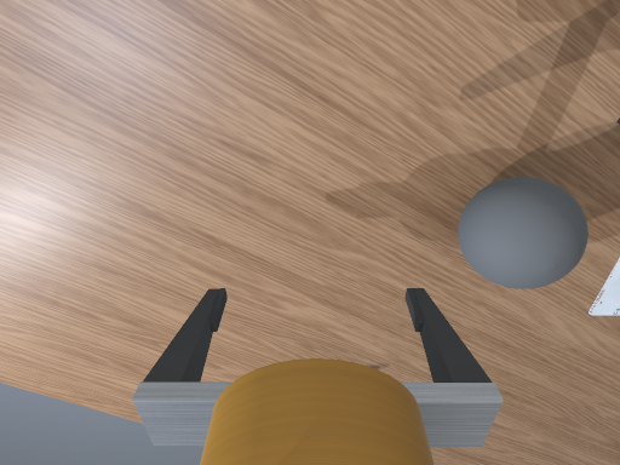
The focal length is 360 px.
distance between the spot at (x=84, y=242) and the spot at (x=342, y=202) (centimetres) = 18
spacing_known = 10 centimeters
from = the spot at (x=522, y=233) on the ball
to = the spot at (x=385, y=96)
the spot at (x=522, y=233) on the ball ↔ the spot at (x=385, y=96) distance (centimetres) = 10
